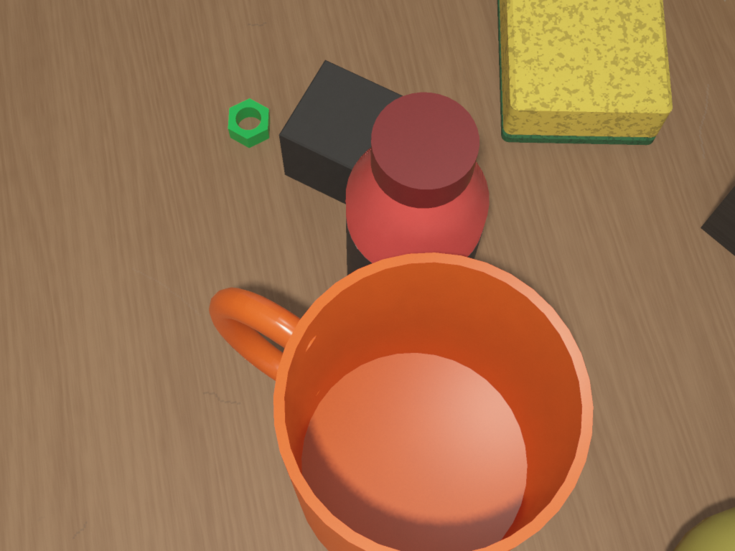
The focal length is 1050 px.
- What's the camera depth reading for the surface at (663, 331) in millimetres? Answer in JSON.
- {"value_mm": 403}
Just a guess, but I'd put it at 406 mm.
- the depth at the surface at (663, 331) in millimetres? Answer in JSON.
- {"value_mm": 403}
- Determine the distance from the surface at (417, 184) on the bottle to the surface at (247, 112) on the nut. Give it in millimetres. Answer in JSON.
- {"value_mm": 162}
